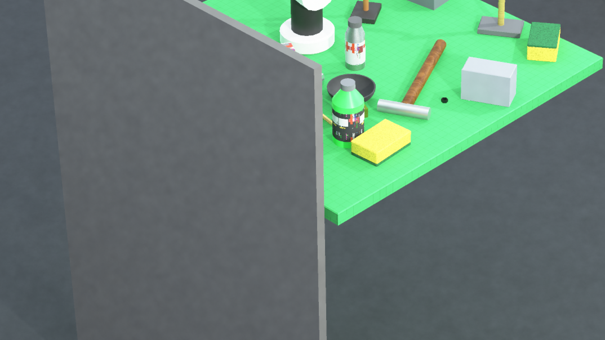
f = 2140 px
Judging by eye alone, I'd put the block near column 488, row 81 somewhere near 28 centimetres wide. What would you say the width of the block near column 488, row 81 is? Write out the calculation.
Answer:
Depth: about 446.4 cm
Edges: (461, 77), (515, 86)
Size in the image = sqrt((515 - 461)^2 + (86 - 77)^2) = 55 px
Physical size = depth * size in the image / focal length = 446.4 * 55 / 2140 = 11.5 cm
